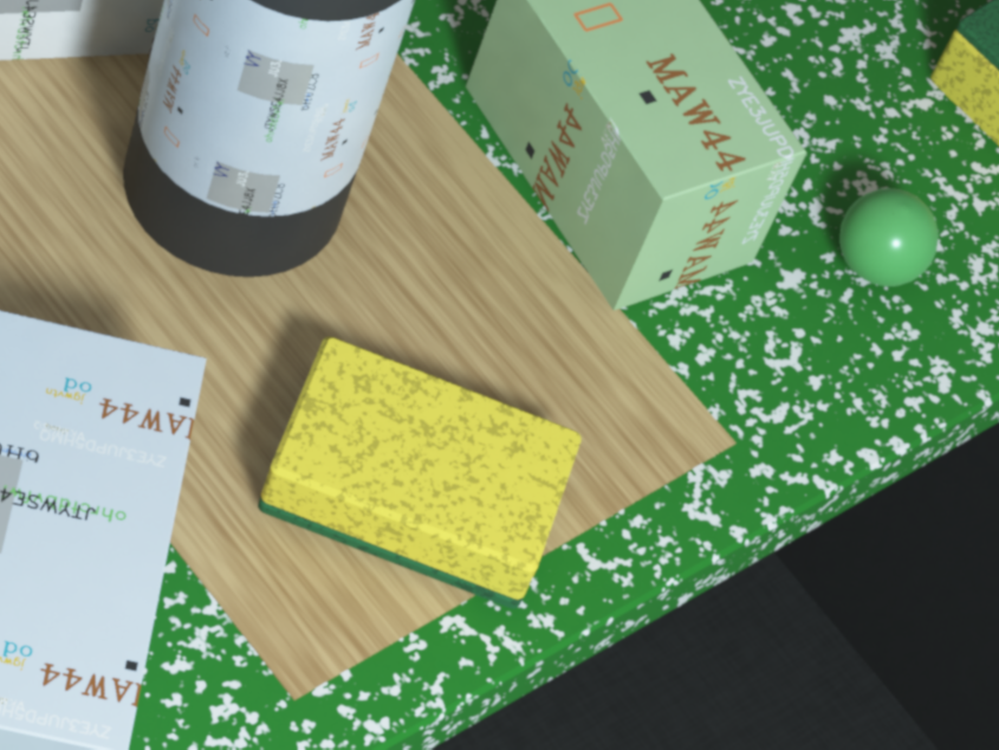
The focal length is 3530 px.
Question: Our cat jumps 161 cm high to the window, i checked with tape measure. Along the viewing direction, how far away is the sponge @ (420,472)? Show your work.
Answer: Actual span ~ 10.3 cm
Edge pixels: (290, 422), (551, 522)
Span in pixels = sqrt((551 - 290)**2 + (522 - 422)**2) = 280 px
Distance = focal length * actual span / span in pixels = 3530 * 10.3 / 280 = 129.9 cm
